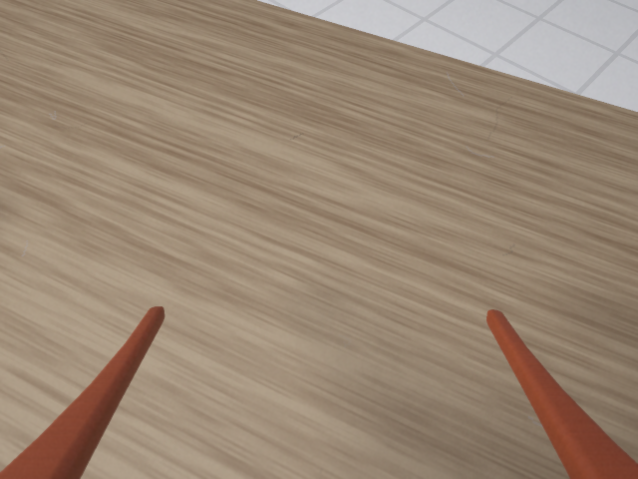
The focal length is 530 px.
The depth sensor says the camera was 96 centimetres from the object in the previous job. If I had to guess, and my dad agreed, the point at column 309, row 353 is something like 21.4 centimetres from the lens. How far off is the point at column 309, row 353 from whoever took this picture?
Approximately 16.7 centimetres.
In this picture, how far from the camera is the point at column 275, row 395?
Approximately 15.9 centimetres.
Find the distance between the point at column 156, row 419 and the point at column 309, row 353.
Approximately 4.9 centimetres.
